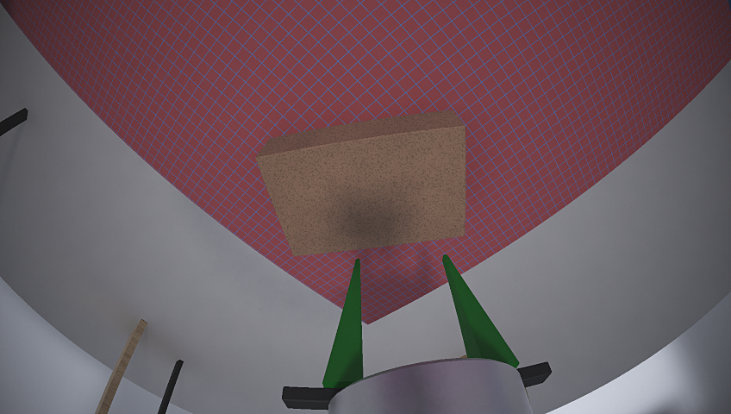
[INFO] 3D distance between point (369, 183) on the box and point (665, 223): 191.9 cm.
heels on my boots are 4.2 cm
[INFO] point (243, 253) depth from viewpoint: 126.2 cm.
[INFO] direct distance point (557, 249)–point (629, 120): 127 cm.
